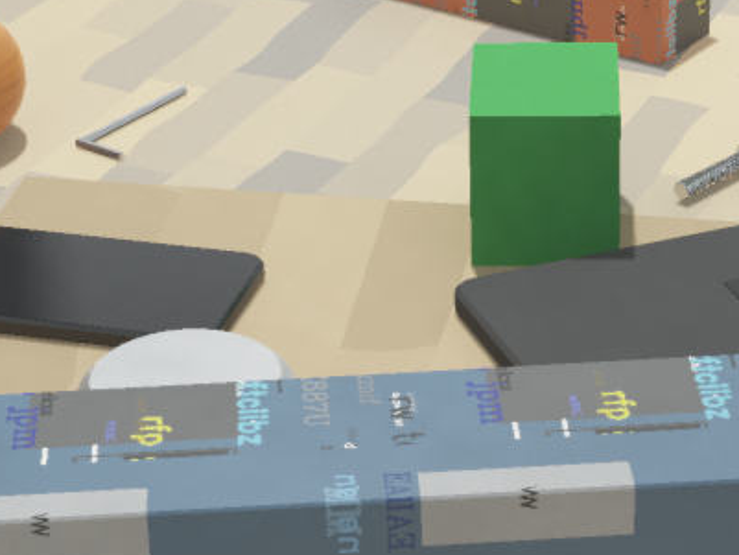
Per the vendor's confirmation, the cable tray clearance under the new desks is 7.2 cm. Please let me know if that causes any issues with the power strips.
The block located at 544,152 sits 114.6 cm from the camera.
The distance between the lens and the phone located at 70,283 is 115.4 cm.
